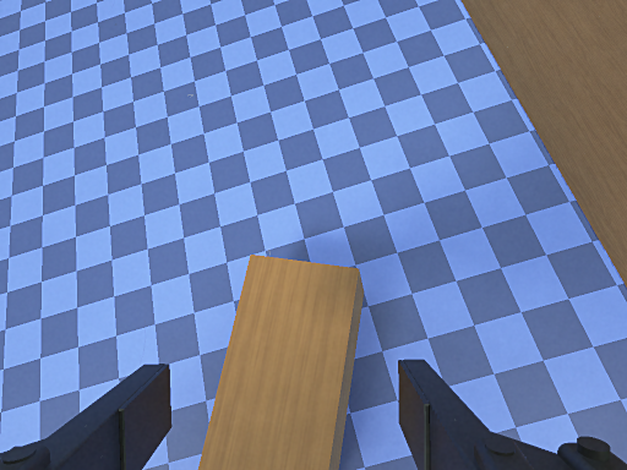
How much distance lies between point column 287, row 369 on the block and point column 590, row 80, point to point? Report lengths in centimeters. 119.9
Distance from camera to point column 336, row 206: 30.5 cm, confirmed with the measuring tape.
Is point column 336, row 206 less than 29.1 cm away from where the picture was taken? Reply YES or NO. NO
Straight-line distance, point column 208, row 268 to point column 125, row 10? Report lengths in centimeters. 31.3
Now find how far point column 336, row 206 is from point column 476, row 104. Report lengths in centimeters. 13.7
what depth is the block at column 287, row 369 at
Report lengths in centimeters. 21.2
